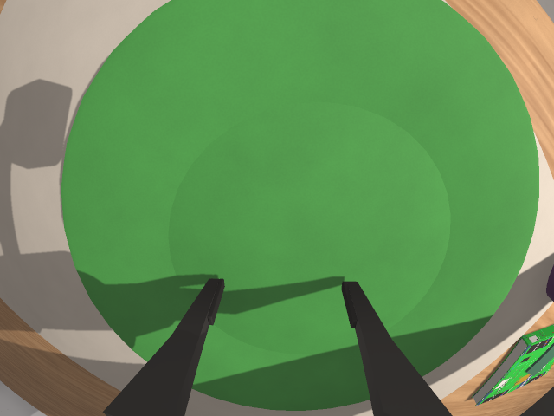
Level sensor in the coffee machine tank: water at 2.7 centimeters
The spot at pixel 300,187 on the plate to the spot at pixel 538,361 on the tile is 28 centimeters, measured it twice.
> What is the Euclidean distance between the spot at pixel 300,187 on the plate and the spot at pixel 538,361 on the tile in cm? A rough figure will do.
28 centimeters.
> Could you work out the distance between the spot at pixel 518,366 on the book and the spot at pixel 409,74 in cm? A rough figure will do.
25 centimeters.
